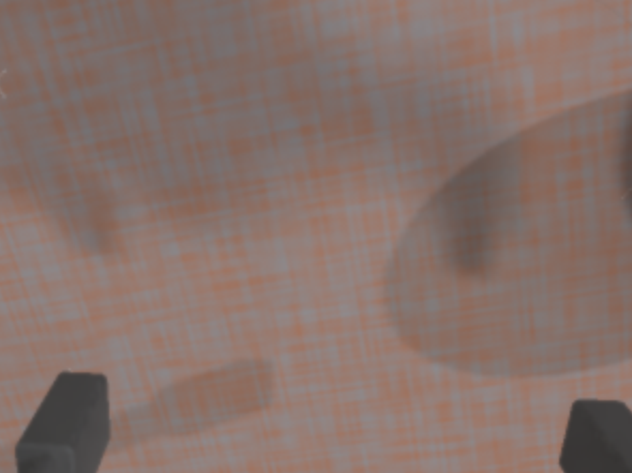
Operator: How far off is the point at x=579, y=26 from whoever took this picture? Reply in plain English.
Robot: 140mm.
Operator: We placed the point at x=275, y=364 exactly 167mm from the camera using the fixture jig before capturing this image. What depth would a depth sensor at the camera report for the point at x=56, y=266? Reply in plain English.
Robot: It's 154mm away.
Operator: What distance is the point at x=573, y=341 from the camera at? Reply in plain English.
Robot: The camera is 167mm from the point at x=573, y=341.
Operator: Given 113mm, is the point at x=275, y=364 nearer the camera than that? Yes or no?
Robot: no
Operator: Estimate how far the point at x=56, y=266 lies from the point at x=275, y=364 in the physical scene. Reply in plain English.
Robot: It comes to 63mm.
